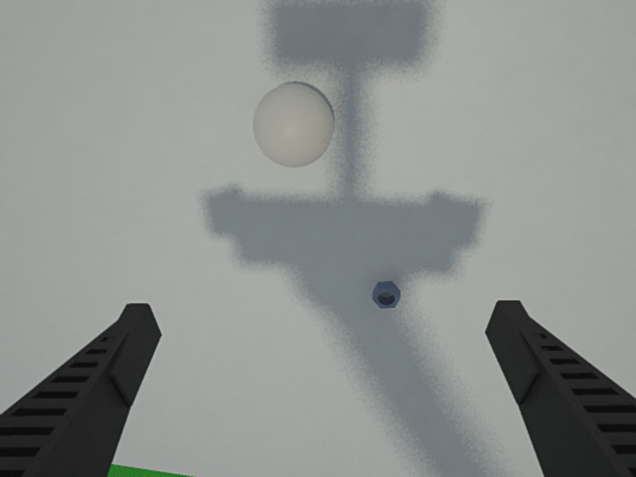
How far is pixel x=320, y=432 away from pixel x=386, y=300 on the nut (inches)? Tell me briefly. They're about 6.6 in apart.
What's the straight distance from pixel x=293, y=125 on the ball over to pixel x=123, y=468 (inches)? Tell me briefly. Roughly 104.9 in in a straight line.
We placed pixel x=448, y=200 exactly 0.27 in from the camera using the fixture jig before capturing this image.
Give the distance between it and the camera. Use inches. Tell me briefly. About 8.4 in, going by the photo. Is 0.27 in a typo?
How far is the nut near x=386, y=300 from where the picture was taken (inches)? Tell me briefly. About 9.9 in.
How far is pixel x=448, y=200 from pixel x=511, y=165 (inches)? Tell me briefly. Straight line: 1.4 in.
